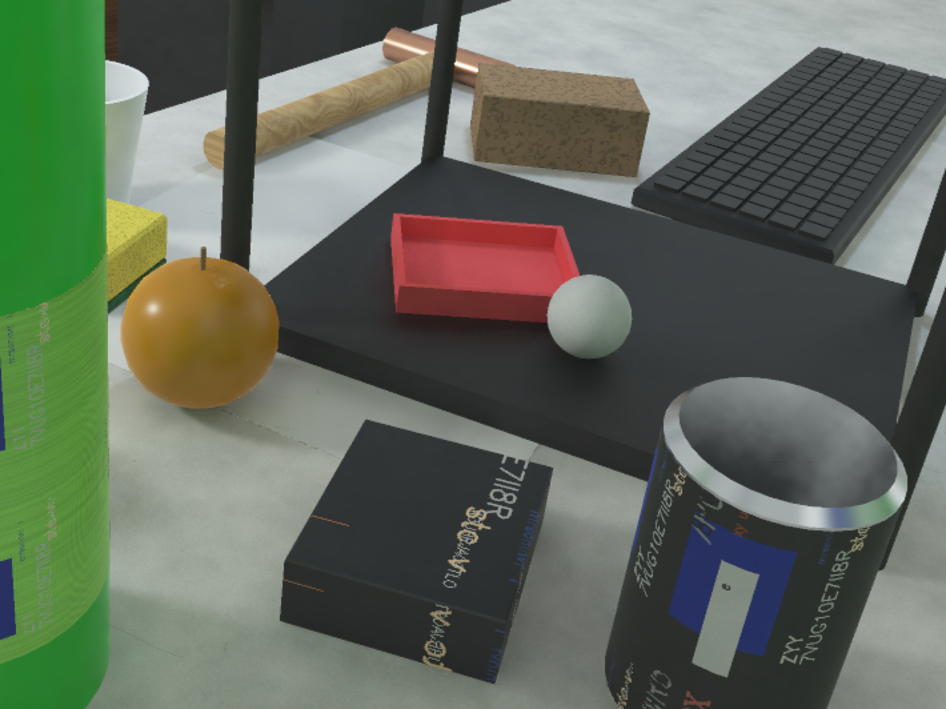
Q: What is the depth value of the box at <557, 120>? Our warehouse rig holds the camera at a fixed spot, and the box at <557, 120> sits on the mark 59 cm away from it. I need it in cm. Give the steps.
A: Distance from the camera = 59.0 cm, as given
There's nothing to calculate: the depth is 59.0 cm.
